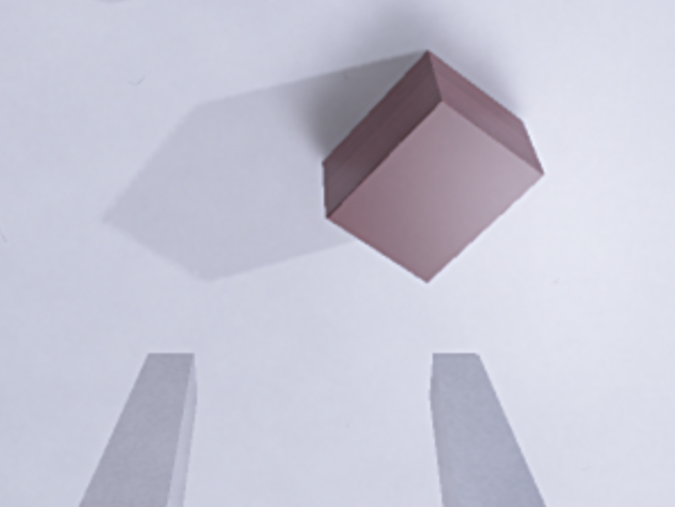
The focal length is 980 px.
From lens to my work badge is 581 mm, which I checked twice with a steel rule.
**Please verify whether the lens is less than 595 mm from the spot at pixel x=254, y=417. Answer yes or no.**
yes

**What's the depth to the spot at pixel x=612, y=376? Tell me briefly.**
Its depth is about 422 mm.

